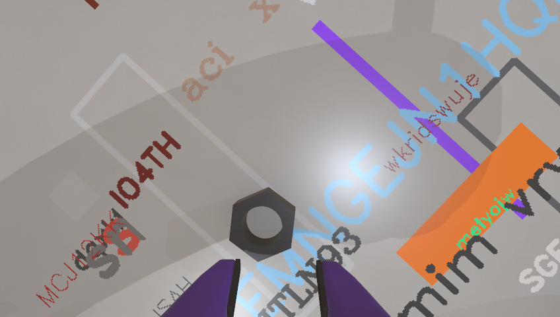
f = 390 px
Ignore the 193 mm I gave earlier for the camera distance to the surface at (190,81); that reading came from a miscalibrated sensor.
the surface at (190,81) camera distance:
172 mm
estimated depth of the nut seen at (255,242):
163 mm
